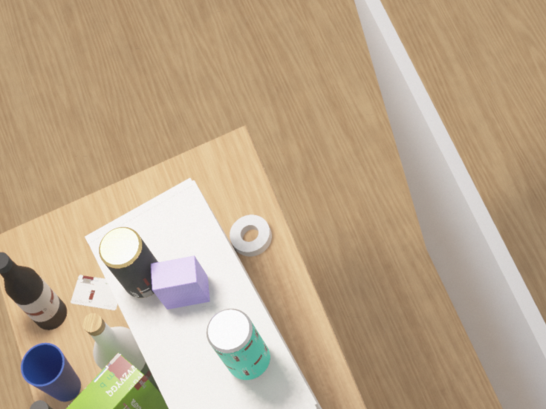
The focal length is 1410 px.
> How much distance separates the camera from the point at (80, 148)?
3.5 metres.
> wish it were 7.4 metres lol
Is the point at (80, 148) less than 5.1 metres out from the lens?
Yes.
